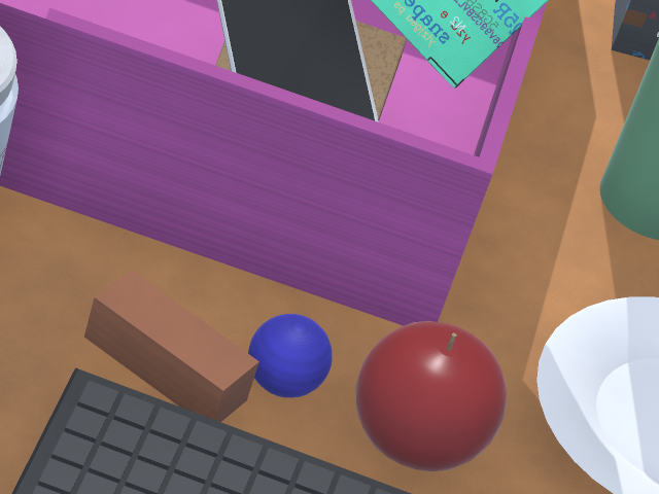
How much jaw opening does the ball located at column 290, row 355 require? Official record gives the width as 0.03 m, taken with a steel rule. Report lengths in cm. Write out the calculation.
Actual size ≈ 3.0 cm (your figure)
No estimate is needed, so the answer is 3.0 cm.
